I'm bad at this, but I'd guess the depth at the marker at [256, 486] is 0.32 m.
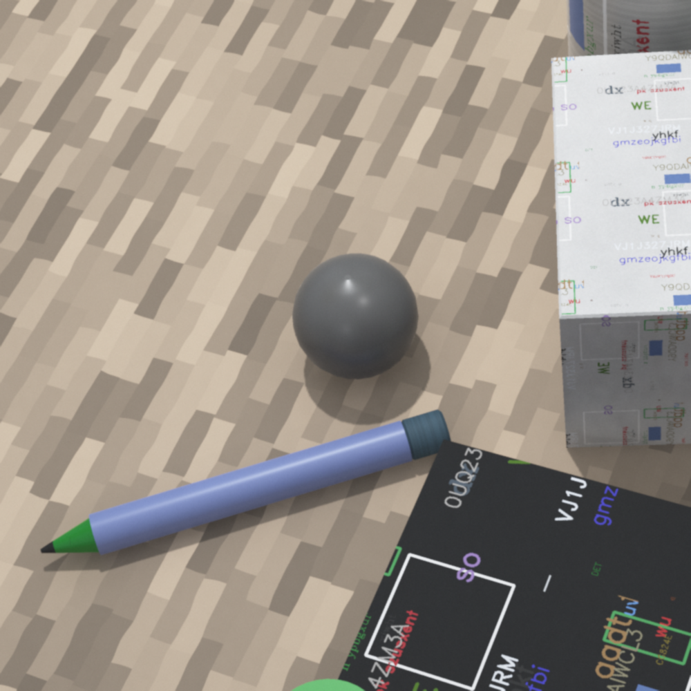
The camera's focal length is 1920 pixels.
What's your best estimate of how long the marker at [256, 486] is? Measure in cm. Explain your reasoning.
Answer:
Distance ≈ 66.9 cm
Edge pixels: (40, 551), (447, 428)
Apparent span = sqrt((447 - 40)^2 + (551 - 428)^2) = 425 px
Real span = distance * apparent span / focal length = 66.9 * 425 / 1920 = 14.8 cm
